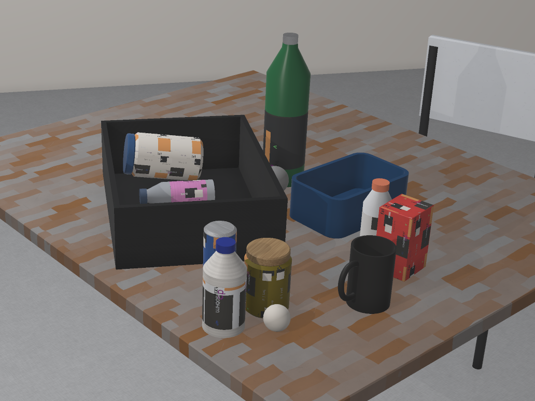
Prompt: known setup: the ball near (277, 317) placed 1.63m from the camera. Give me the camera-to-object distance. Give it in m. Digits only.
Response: 1.63

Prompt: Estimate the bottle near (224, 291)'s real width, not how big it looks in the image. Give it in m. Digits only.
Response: 0.07

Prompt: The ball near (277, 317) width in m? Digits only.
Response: 0.05

